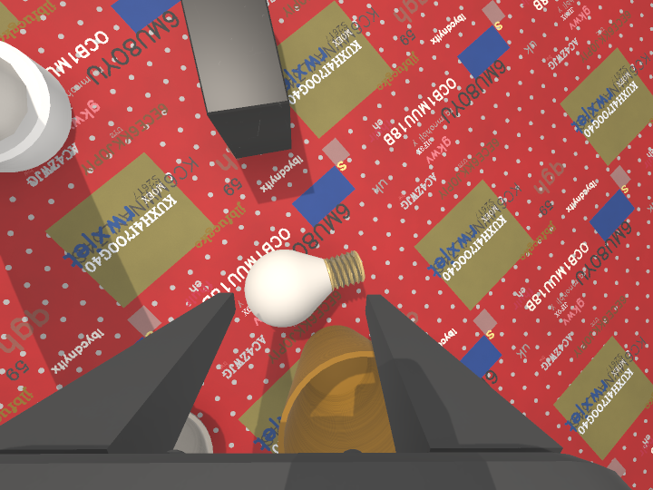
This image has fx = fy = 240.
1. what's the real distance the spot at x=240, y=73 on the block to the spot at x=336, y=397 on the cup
approximately 243 millimetres
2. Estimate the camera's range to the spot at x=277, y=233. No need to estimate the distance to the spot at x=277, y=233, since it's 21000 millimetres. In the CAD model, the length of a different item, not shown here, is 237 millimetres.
It looks closer to 210 millimetres, so I'd double-check that 21000 millimetres.
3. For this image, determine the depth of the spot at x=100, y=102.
approximately 194 millimetres
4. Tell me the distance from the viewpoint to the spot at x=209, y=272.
approximately 202 millimetres
